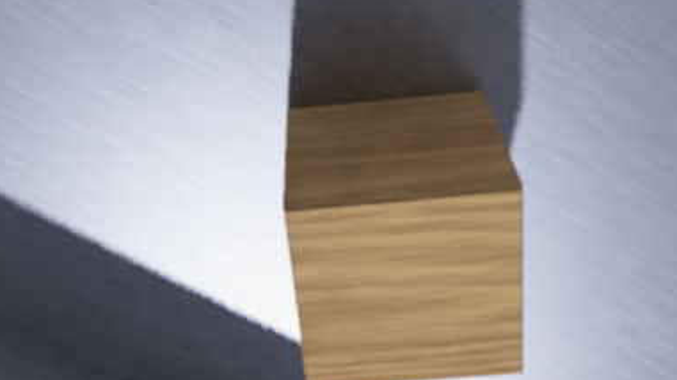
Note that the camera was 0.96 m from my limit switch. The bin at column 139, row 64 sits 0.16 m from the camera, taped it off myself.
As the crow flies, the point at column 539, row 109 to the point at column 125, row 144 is 0.076 m.
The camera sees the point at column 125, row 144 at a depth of 0.168 m.
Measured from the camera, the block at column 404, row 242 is 0.138 m away.
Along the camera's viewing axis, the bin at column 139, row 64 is 0.16 m out.
